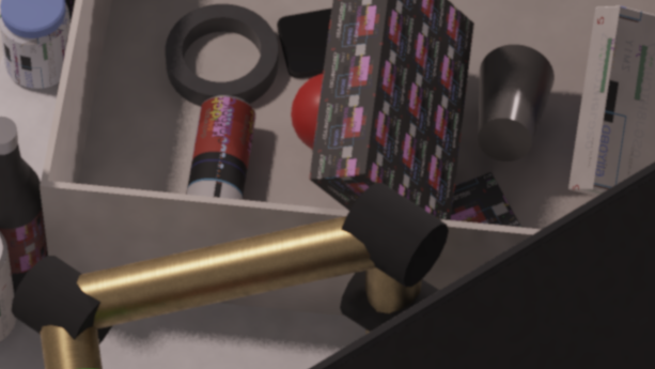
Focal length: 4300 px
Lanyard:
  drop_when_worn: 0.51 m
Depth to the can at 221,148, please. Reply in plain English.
Depth: 4.04 m.
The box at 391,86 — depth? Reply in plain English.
Around 3.92 m.
